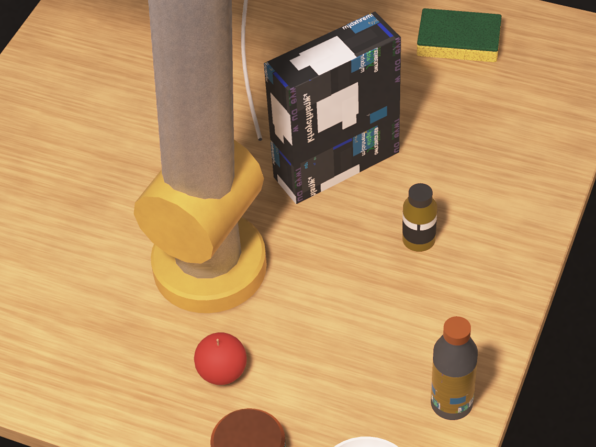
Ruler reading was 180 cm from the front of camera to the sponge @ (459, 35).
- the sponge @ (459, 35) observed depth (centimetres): 180
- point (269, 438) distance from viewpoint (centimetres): 143
